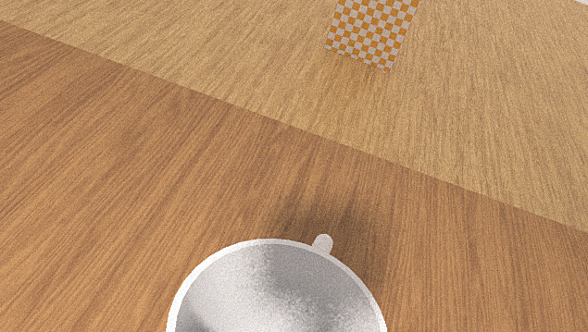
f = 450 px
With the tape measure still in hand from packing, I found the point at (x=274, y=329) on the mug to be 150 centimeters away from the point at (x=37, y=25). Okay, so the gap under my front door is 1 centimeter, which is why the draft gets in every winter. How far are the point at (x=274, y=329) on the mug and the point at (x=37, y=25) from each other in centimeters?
150 centimeters
